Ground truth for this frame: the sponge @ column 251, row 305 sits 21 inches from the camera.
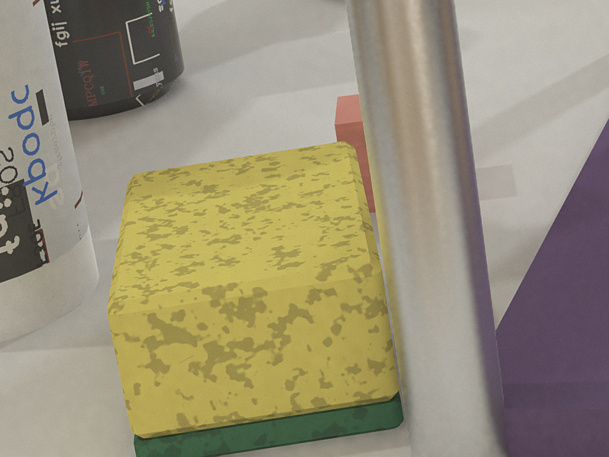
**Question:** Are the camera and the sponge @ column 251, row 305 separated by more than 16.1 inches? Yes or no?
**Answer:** yes

